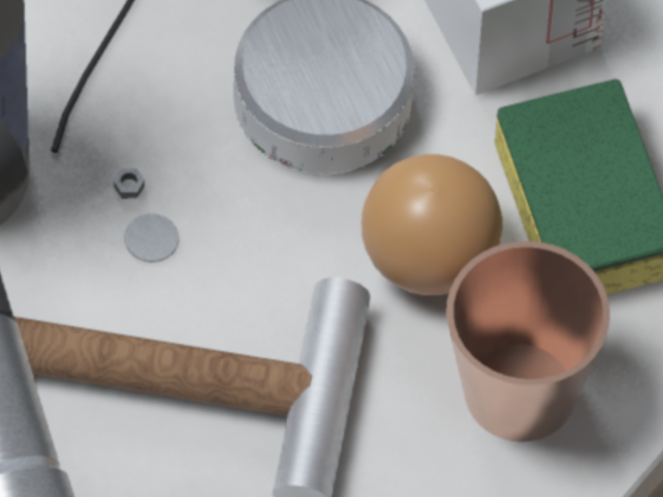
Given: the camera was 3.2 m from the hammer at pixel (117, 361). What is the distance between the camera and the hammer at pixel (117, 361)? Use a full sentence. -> The hammer at pixel (117, 361) is at a depth of 3.2 m.
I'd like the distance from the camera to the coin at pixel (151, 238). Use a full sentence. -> The range from the camera to the coin at pixel (151, 238) is 3.26 m.
